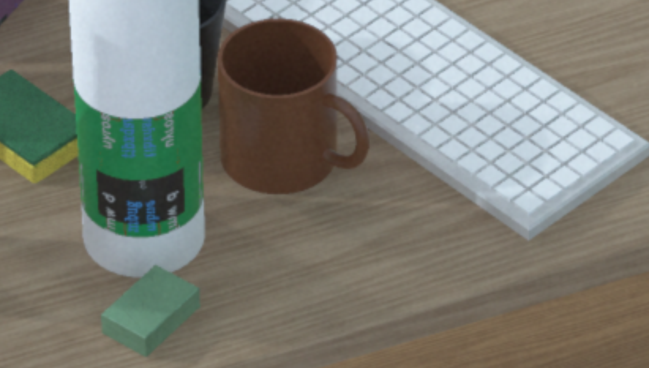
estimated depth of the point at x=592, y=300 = 3.83 m
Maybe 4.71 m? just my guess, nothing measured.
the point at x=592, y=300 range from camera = 3.83 m
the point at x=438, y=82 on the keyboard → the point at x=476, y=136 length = 0.06 m
